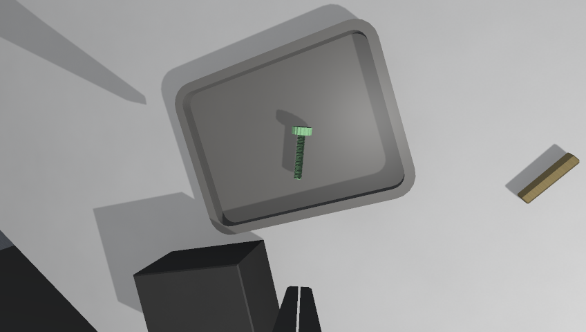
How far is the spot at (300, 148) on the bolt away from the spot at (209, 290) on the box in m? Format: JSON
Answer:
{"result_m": 0.098}
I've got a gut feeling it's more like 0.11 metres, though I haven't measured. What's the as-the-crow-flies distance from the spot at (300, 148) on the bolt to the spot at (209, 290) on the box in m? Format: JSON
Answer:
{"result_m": 0.098}
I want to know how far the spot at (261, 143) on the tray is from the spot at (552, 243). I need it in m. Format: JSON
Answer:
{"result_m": 0.172}
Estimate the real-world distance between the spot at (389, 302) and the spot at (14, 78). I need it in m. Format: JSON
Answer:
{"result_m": 0.325}
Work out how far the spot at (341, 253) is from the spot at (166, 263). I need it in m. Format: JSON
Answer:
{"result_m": 0.114}
